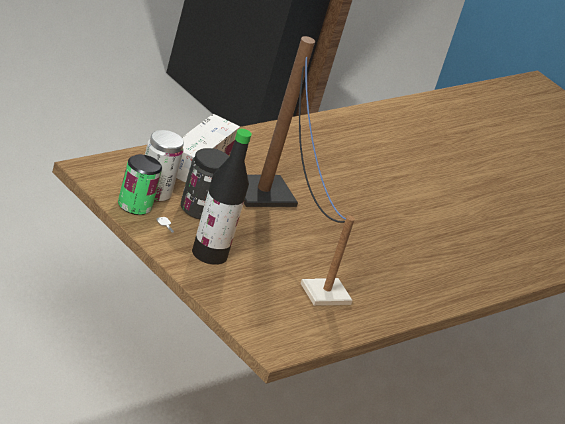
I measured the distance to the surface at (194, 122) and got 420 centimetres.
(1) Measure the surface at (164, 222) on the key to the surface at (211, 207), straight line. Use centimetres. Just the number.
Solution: 13
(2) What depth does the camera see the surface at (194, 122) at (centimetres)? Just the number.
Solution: 420
